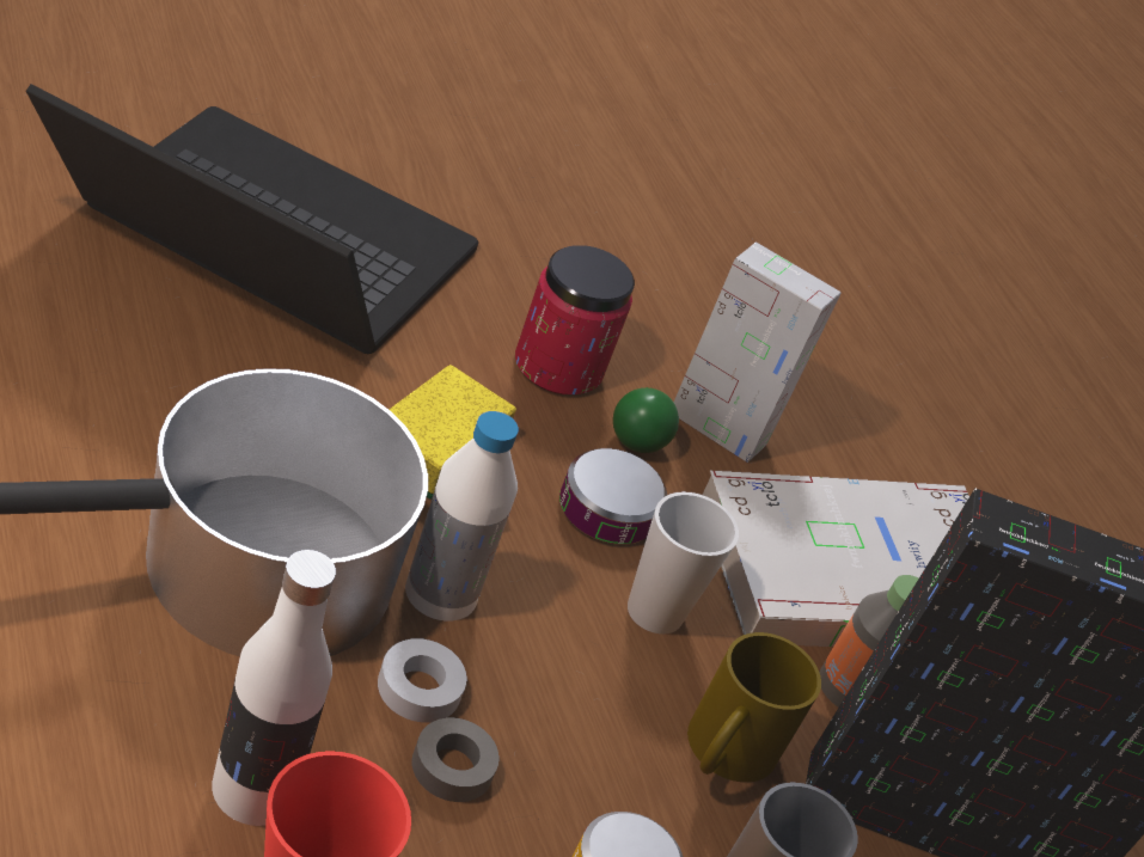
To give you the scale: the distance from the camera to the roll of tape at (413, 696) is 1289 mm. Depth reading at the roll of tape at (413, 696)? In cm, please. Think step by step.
Distance = 128.9 cm (given)
No estimate is needed, so the answer is 128.9 cm.
